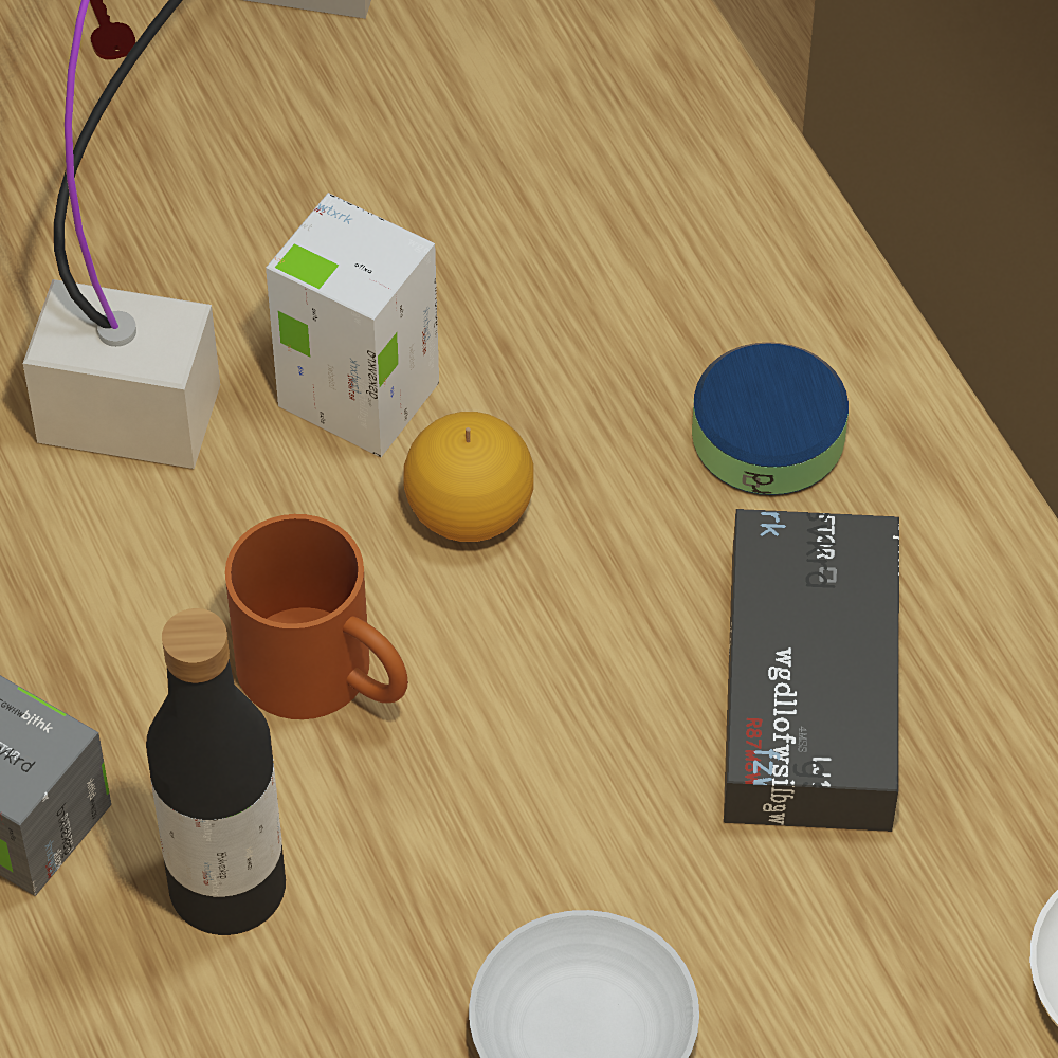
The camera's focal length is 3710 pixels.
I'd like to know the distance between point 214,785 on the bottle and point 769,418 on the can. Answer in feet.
~1.4 ft.
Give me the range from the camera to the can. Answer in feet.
~6.6 ft.
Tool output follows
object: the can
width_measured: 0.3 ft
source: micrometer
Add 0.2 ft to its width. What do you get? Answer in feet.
0.5 ft.
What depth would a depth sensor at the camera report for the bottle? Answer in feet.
~6.3 ft.
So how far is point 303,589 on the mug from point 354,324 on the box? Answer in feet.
~0.5 ft.
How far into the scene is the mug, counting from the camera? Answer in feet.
~7.1 ft.
